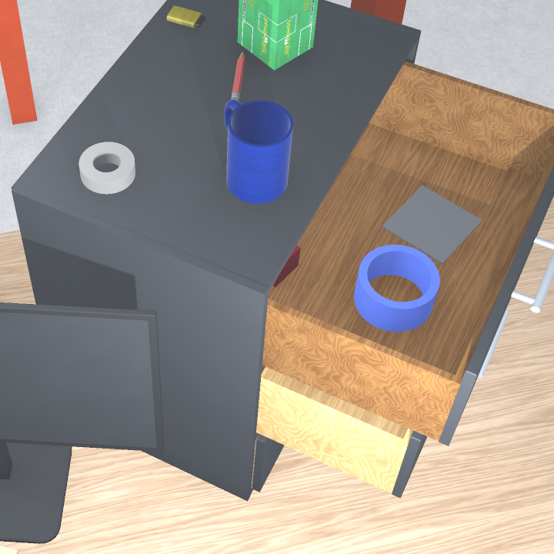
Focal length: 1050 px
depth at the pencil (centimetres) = 128.9
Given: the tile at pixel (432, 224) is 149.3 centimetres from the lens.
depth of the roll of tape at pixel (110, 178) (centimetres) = 129
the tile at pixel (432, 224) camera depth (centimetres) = 149.3
